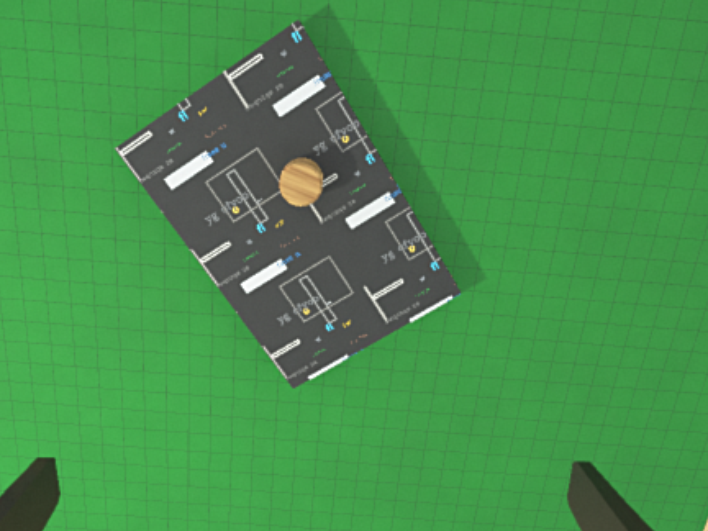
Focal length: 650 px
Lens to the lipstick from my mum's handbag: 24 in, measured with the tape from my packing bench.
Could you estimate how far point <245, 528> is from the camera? Point <245, 528> sits about 19.1 in away.
